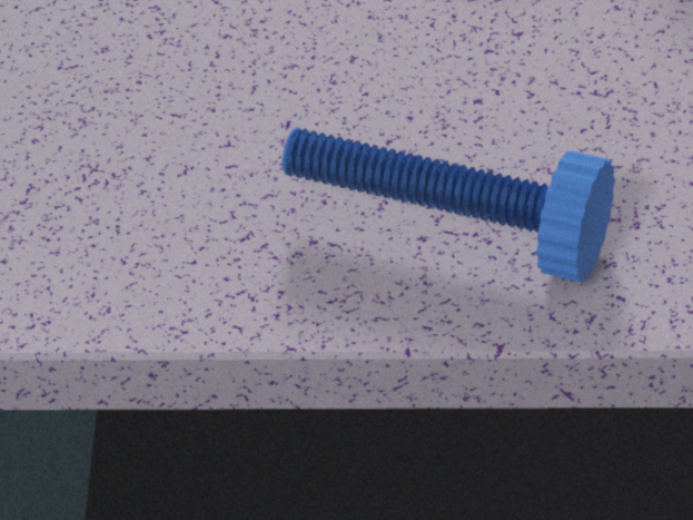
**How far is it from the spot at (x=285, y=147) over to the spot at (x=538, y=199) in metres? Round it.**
Looks like 0.1 metres.

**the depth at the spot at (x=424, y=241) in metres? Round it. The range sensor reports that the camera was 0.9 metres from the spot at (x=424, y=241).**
0.9 metres.

